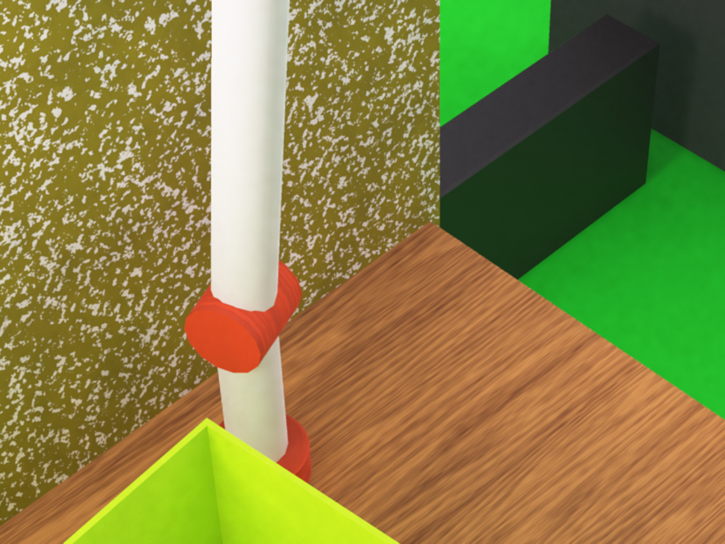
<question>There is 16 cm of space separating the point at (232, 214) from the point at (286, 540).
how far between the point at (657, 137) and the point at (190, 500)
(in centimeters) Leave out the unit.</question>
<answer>123.4</answer>
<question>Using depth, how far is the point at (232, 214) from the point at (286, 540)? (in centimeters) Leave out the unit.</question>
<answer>16</answer>
